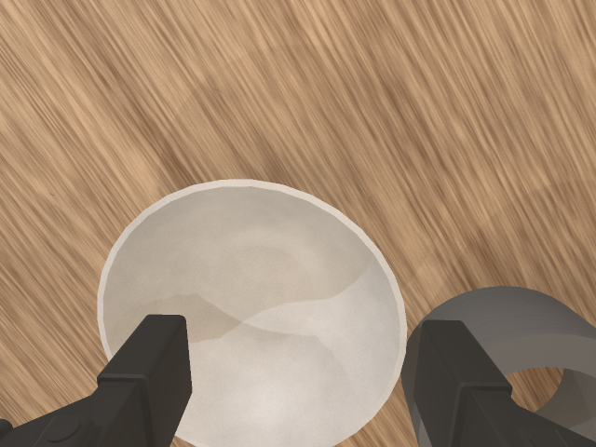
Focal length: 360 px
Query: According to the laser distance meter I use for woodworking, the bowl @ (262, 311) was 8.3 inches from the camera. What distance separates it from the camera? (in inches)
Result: 8.3 inches, as you mentioned.
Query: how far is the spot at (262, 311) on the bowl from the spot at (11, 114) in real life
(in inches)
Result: Straight line: 7 inches.
